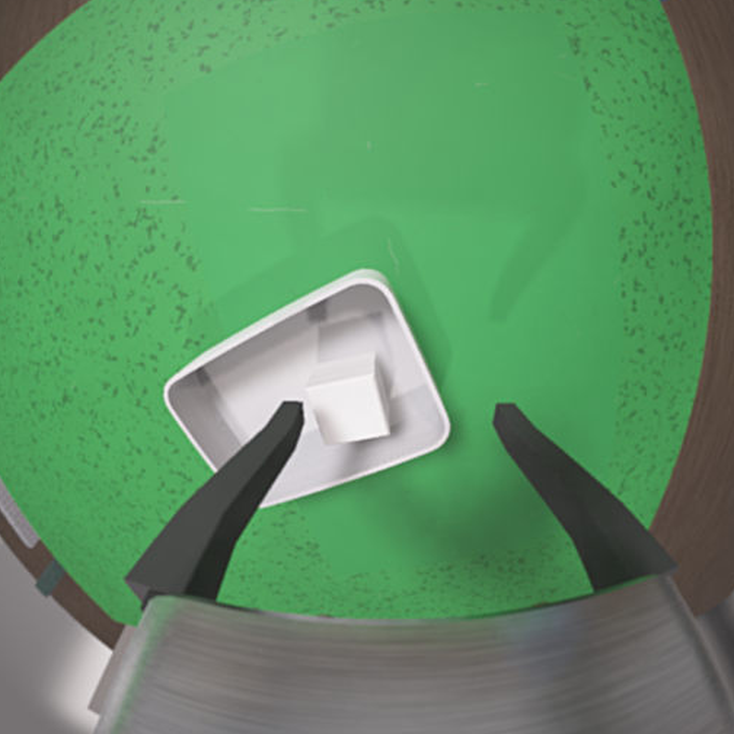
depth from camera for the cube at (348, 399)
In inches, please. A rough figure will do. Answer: 6 in
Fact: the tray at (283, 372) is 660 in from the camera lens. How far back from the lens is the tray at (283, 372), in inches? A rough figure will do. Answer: Roughly 7 in. The 660 in figure must have the wrong number or unit.
